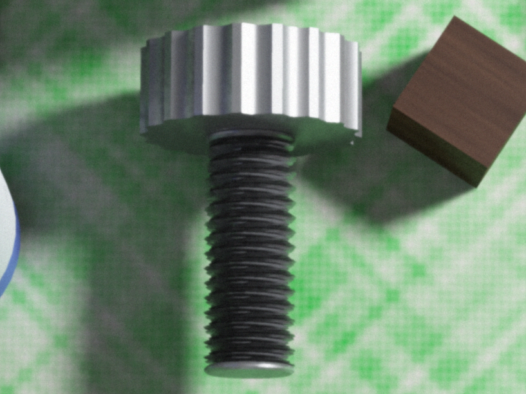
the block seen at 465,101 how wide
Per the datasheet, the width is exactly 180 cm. Roughly 2.5 cm. The 180 cm figure must have the wrong number or unit.
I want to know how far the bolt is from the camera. 53.5 cm
